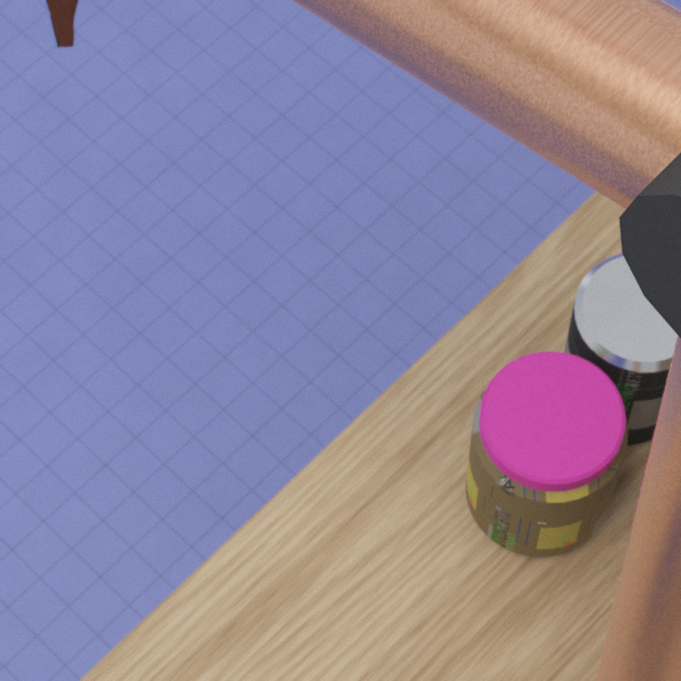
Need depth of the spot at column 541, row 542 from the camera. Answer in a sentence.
The spot at column 541, row 542 sits 105.4cm from the camera.

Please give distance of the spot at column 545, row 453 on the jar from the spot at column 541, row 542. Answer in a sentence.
The segment joining the spot at column 545, row 453 on the jar and the spot at column 541, row 542 has a length of 8.3cm.

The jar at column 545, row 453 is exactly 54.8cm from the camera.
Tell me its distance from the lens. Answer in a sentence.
Along the camera's viewing axis, the jar at column 545, row 453 is 54.8cm out.

